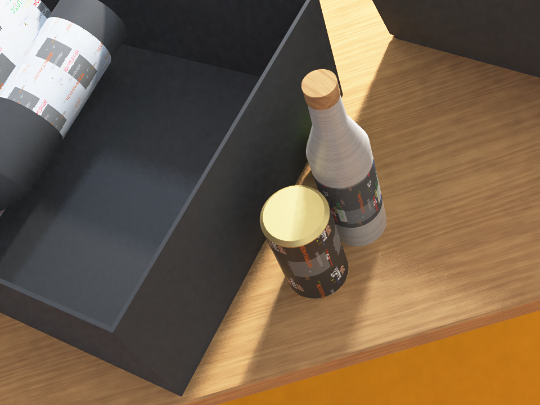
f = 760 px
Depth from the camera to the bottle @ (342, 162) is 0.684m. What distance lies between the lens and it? 0.684m
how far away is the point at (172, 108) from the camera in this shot roughly 0.969m
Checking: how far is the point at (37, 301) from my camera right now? roughly 0.666m
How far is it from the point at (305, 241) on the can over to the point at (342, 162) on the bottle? roughly 0.078m
